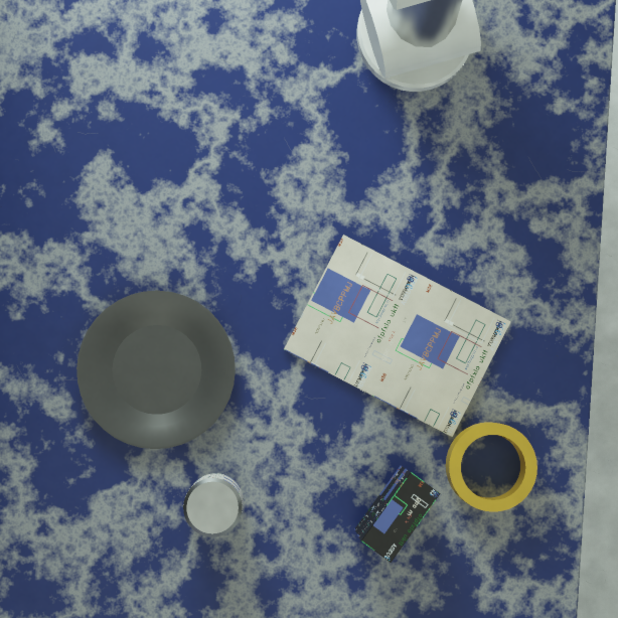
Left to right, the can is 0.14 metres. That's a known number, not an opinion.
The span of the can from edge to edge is 0.14 metres.
